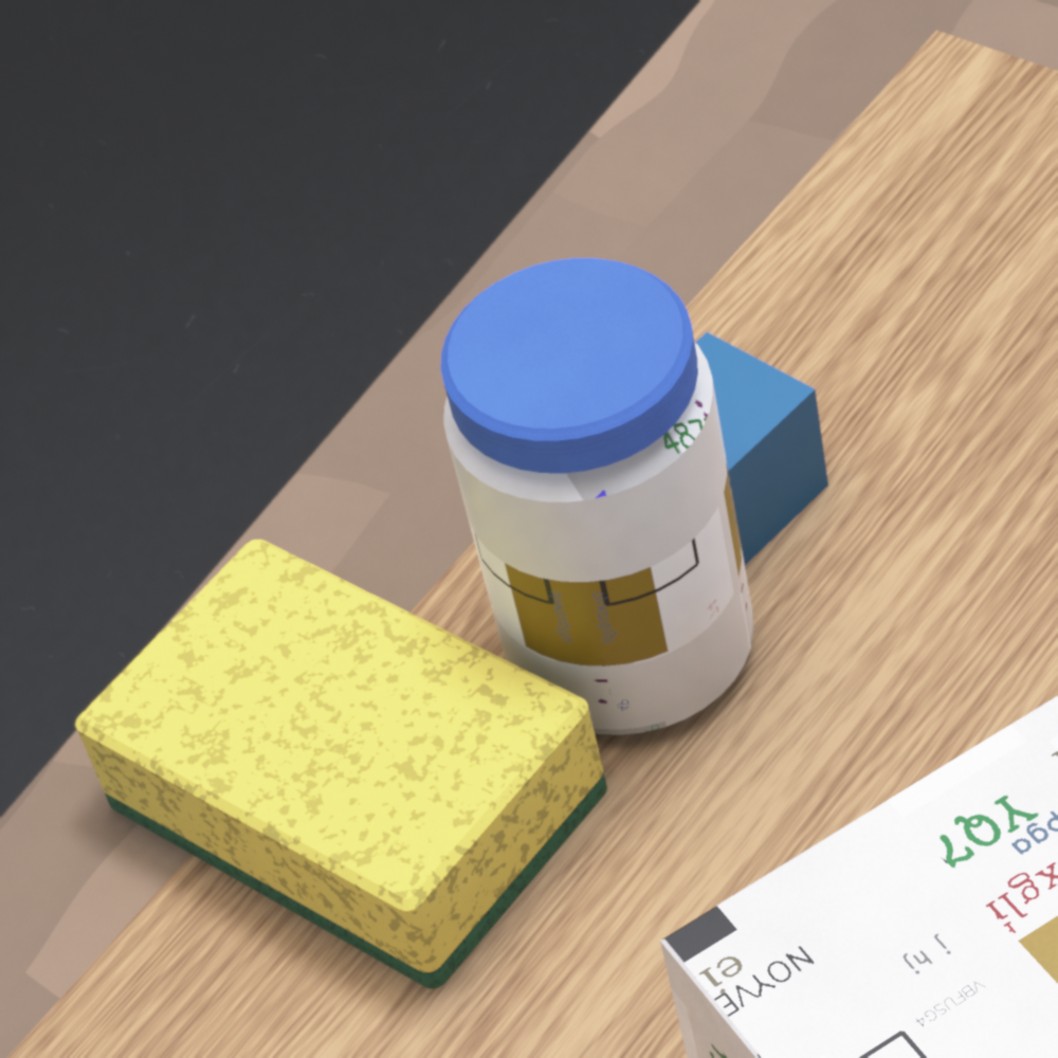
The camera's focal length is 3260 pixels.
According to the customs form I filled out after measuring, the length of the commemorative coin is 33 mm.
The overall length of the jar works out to 122 mm.
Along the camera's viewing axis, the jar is 748 mm out.
